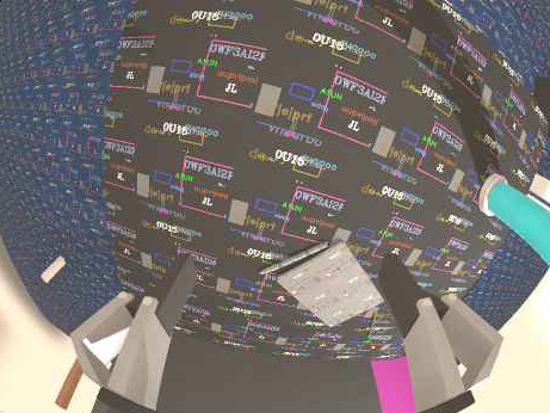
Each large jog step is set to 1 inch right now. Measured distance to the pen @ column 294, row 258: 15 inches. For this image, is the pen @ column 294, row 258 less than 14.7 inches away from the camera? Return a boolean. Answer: False
